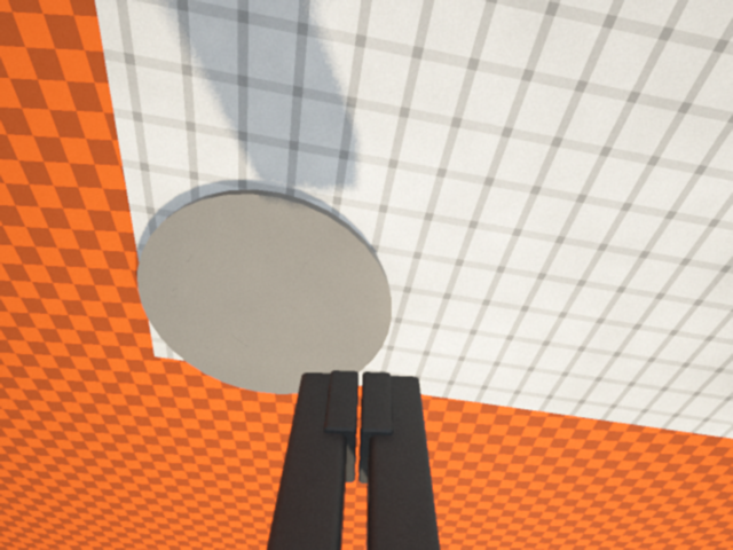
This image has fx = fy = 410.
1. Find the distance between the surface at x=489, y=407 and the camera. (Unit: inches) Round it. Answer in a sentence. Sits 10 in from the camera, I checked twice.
The distance from the camera to the surface at x=489, y=407 is 10 in.
